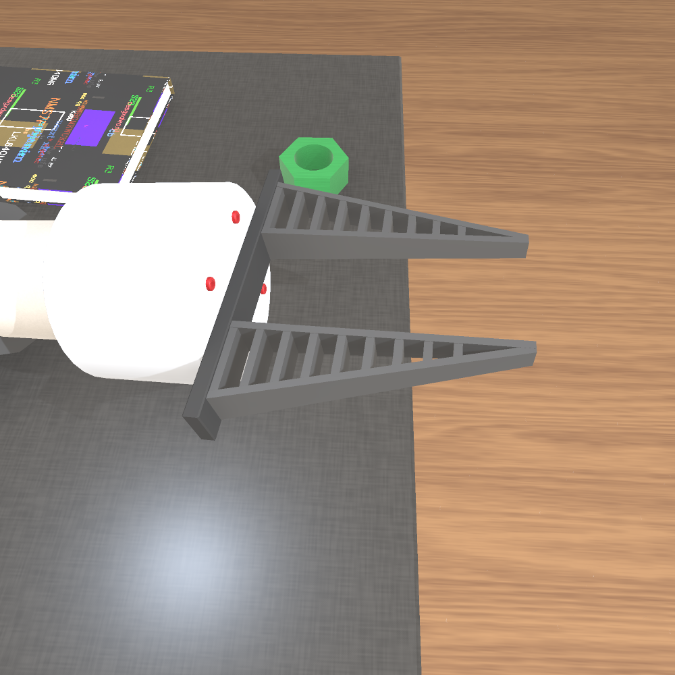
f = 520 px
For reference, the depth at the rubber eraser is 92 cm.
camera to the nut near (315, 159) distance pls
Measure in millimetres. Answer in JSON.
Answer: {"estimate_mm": 347}
